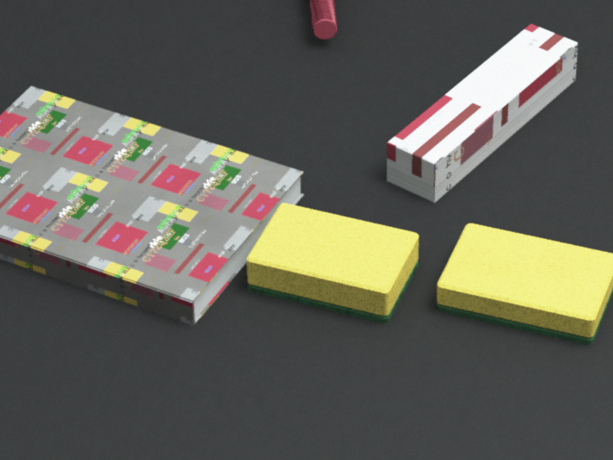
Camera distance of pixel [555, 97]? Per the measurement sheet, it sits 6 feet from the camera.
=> That's 6 feet.
